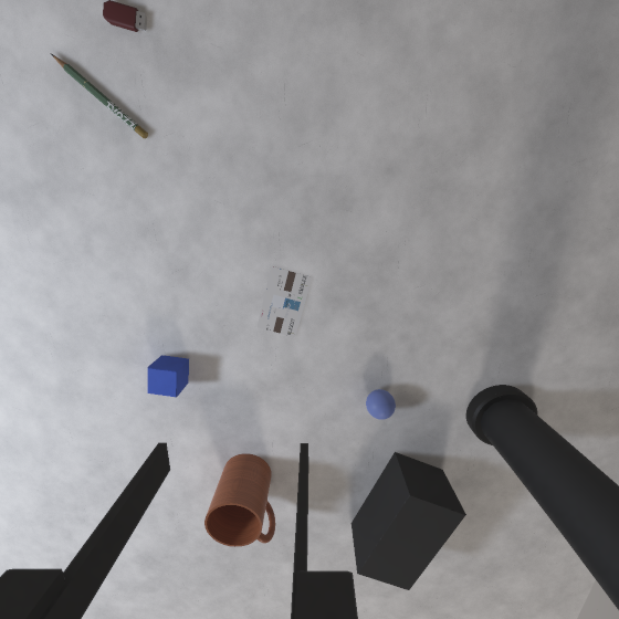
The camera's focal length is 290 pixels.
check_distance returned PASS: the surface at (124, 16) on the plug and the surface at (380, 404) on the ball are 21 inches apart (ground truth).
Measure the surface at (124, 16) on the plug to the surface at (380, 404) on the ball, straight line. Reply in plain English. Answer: A straight line from the surface at (124, 16) on the plug to the surface at (380, 404) on the ball would be 21 inches long.
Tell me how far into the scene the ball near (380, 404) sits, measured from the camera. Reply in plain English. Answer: The z-distance from the camera to the ball near (380, 404) is 15.6 inches.
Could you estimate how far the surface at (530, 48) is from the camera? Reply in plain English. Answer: The depth of the surface at (530, 48) is 12.4 inches.
